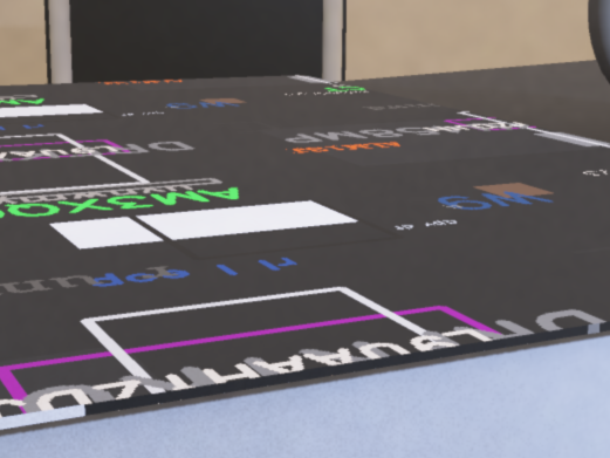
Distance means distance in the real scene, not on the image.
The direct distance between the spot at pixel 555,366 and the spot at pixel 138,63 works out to 161 cm.
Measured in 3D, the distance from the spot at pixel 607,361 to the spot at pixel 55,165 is 11 cm.
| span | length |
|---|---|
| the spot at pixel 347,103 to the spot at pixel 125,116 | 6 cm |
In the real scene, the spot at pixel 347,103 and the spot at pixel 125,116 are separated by 6 cm, point to point.
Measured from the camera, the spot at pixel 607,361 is 13 cm away.
